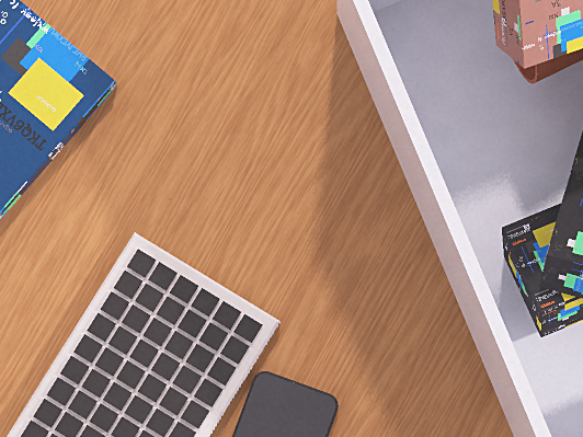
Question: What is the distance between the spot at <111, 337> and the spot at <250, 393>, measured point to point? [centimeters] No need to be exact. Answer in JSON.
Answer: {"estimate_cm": 11}

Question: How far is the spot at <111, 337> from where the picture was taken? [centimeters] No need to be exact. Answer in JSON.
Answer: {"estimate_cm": 179}

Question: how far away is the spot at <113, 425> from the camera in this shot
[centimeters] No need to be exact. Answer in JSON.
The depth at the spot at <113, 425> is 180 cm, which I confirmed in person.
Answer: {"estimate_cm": 180}

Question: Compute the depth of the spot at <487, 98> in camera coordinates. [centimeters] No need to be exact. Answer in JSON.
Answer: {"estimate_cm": 184}

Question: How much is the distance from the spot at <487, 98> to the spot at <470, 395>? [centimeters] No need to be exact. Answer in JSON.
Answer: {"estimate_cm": 23}

